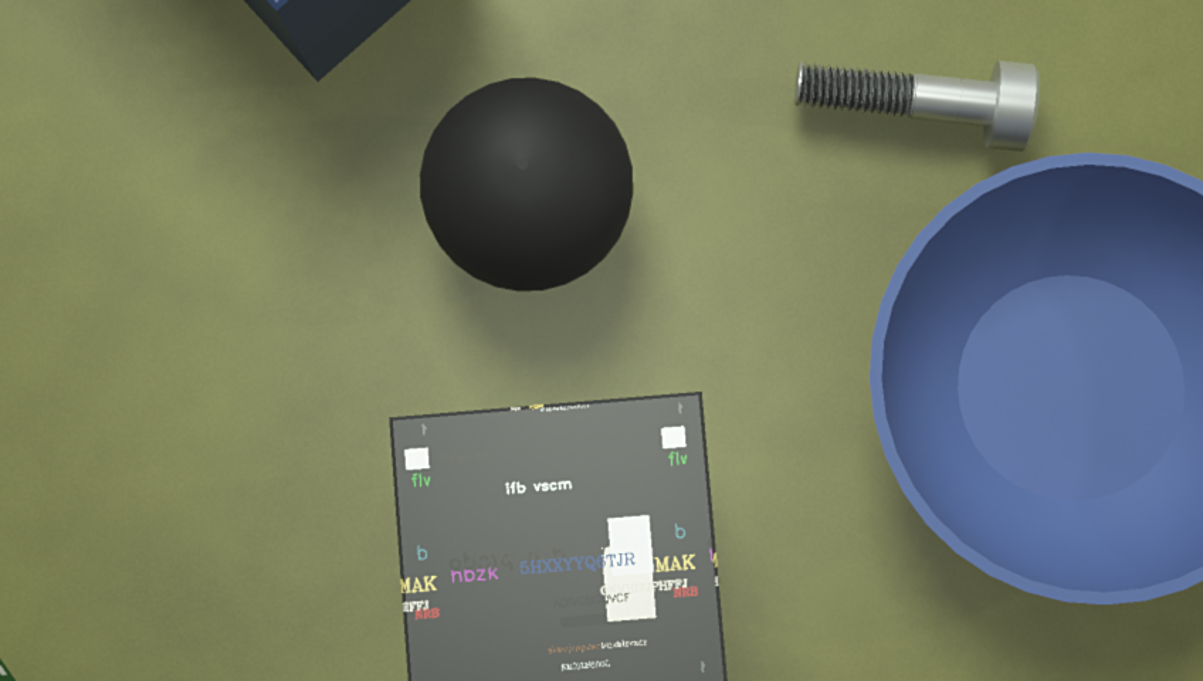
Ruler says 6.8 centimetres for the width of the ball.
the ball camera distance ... 69 centimetres.
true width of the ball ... 6.8 centimetres.
